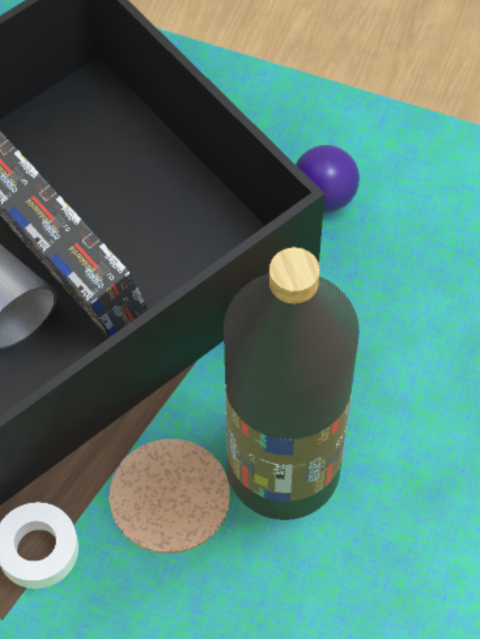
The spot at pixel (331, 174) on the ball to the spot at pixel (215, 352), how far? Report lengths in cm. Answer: Somewhere around 17.5 centimeters.
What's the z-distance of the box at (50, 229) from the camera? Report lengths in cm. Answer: The depth is 120.2 centimeters.
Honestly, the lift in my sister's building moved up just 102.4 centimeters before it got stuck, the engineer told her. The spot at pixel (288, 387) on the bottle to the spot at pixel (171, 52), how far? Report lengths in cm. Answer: About 38 centimeters, straight-line.
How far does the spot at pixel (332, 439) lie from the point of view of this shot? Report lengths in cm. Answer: 108.6 centimeters, roughly.
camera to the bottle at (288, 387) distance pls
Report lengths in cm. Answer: Depth: 98.3 centimeters.
